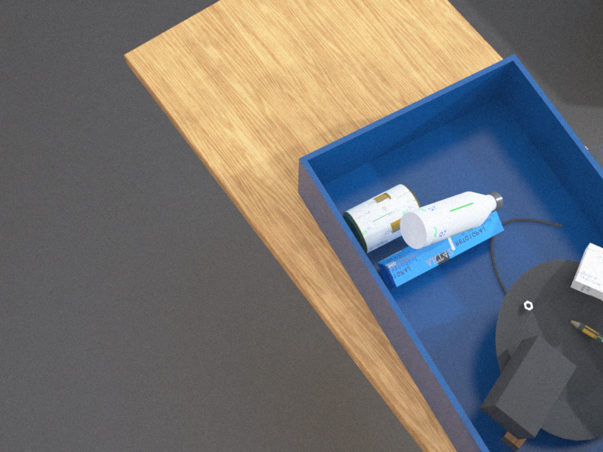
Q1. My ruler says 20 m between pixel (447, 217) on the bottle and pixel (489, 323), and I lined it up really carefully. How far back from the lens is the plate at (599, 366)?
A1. Around 149 cm.

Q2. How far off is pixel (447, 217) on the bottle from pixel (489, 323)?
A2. I think there's been a mix-up: it looks like 20 cm, not 20 m.

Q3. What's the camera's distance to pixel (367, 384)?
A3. That's 233 cm.

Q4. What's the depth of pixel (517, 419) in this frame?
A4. It's 134 cm away.

